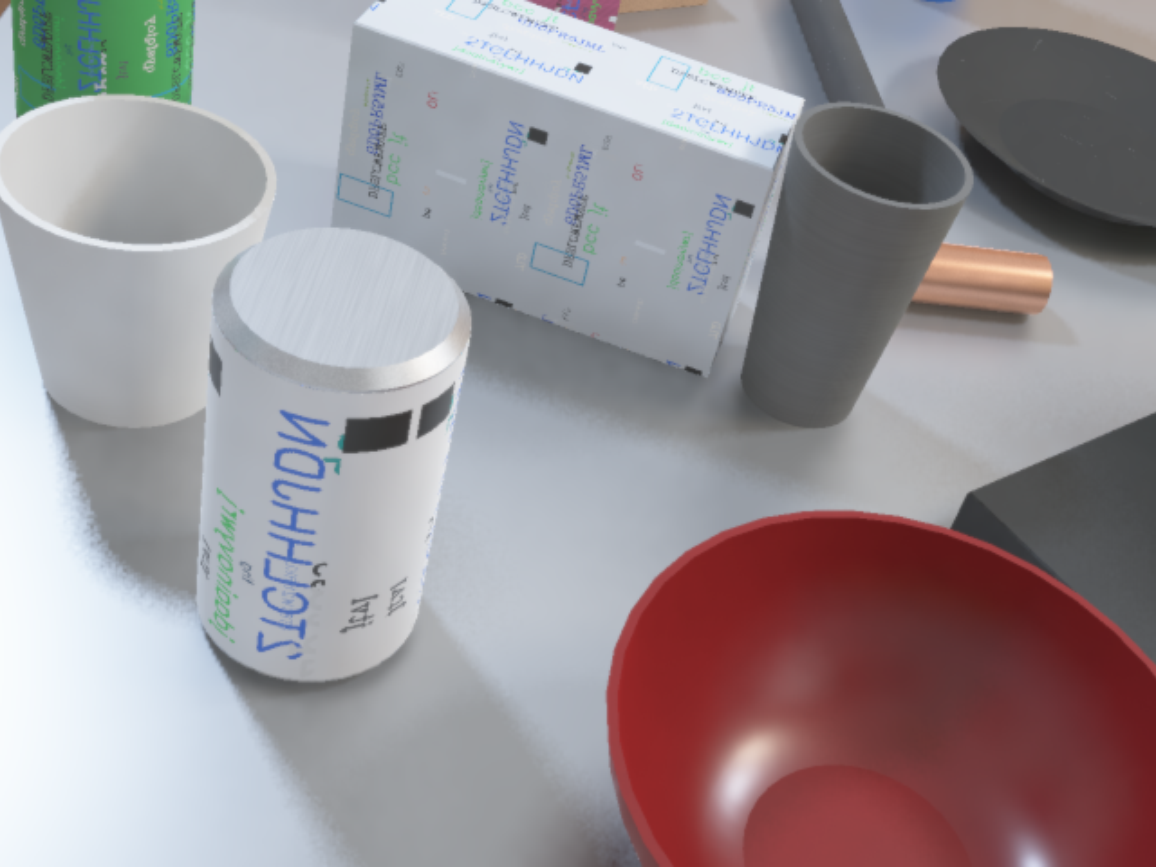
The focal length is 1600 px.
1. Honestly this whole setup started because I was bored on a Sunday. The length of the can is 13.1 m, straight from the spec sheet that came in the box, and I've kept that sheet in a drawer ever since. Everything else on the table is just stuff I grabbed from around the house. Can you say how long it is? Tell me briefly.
I think there's been a mix-up: it looks like 13.1 cm, not 13.1 m.
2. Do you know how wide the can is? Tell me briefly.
Around 6.3 cm across.
